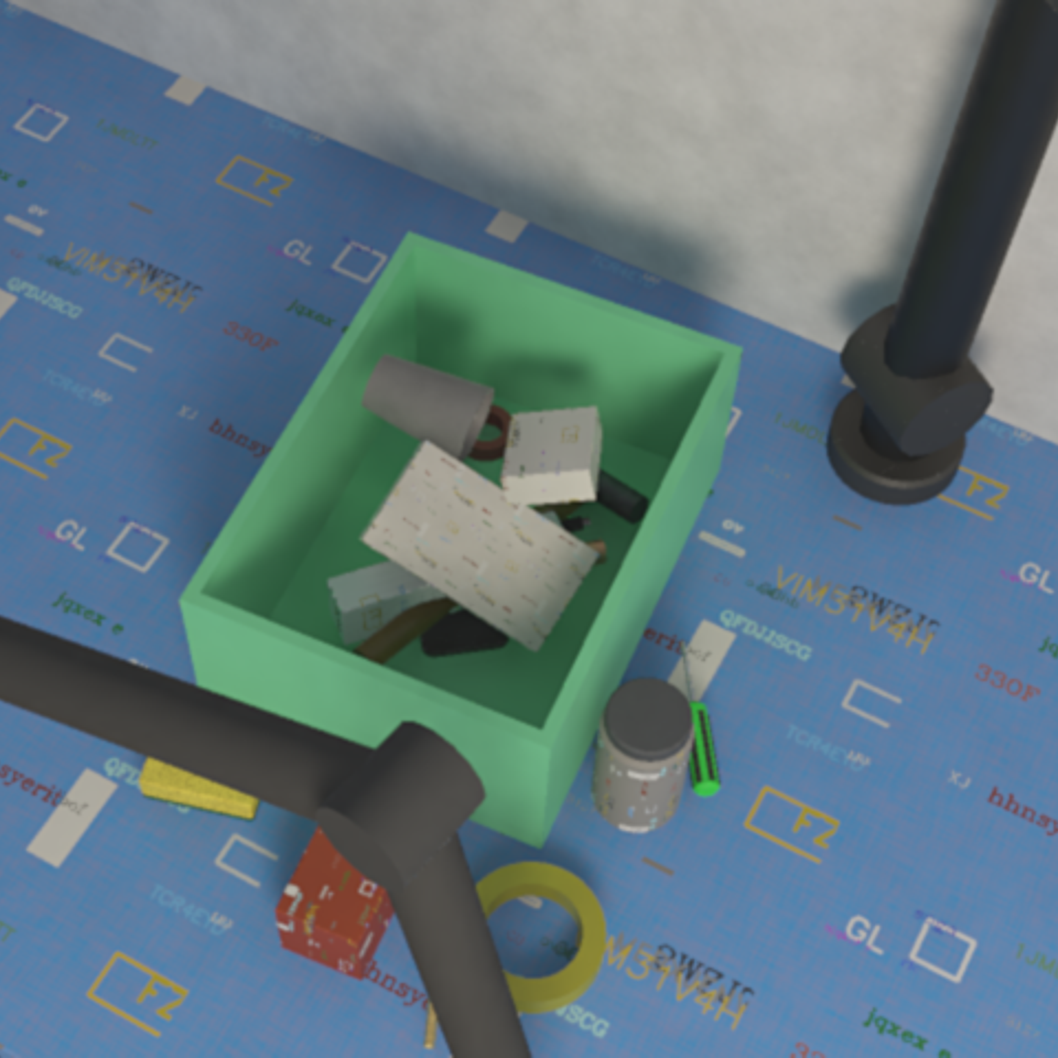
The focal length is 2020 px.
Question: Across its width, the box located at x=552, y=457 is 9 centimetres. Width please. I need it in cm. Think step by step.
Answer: Actual span ≈ 9.0 cm, as given
No estimate is needed, so the answer is 9.0 cm.
